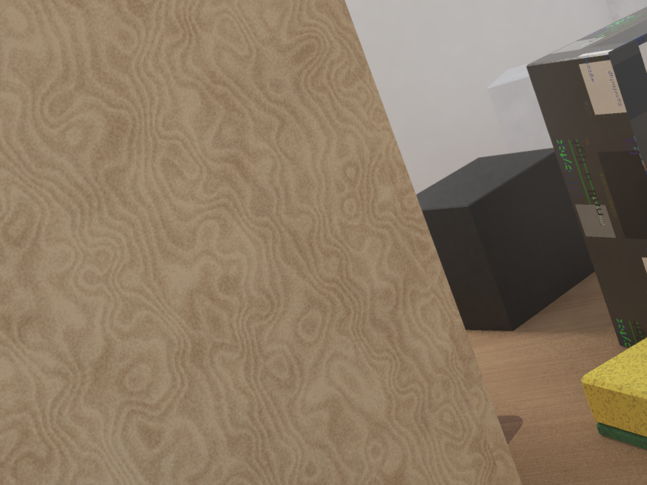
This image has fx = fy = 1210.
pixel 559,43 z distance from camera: 4253 mm.
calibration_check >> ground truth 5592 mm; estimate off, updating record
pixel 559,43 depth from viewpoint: 5592 mm.
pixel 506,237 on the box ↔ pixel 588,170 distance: 162 mm.
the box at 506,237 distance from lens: 940 mm.
